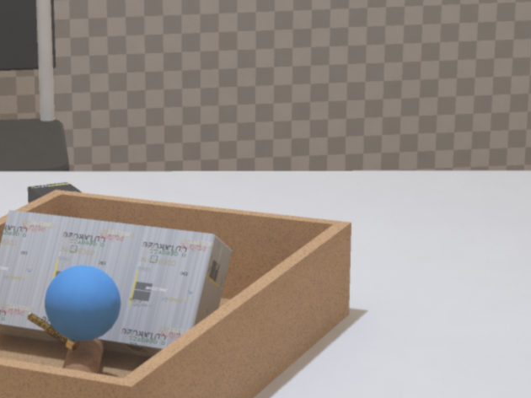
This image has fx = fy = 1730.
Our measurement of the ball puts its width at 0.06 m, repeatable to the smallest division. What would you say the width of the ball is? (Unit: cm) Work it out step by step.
Real size = 6.0 cm (given)
No estimate is needed, so the answer is 6.0 cm.
